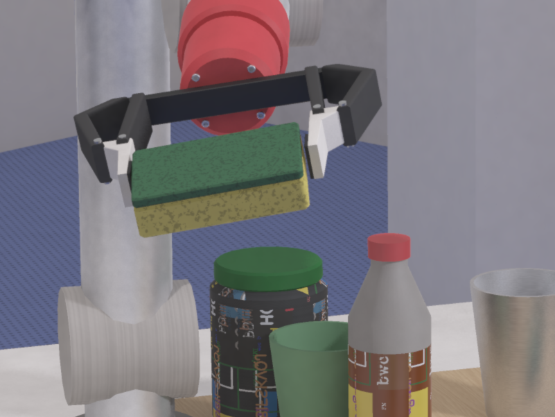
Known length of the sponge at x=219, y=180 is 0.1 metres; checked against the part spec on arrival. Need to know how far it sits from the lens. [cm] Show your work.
Real span = 10.0 cm, as given
Edges: (132, 195), (305, 164)
Span in the image = √((305 - 132)² + (195 - 164)²) = 176 px
Focal length ≈ 3040 px
Depth = focal length × real span / span in the image = 3040 × 10.0 / 176 = 172.7 cm
